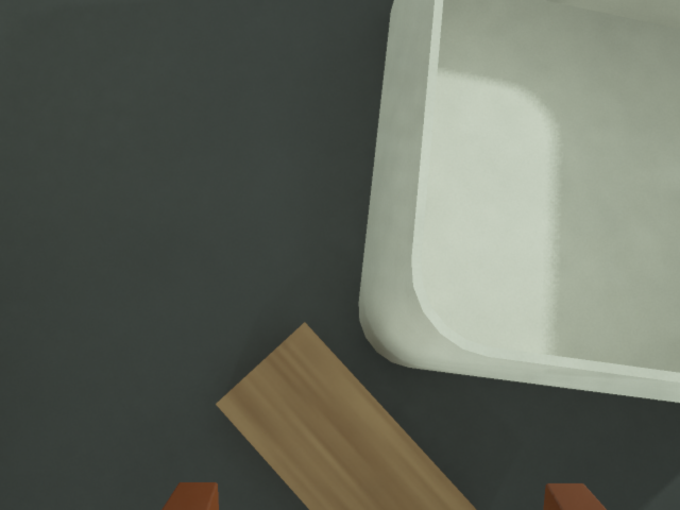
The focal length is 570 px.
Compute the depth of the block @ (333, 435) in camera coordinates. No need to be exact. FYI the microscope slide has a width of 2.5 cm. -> 17 cm
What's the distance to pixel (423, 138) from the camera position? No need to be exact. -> 15 cm
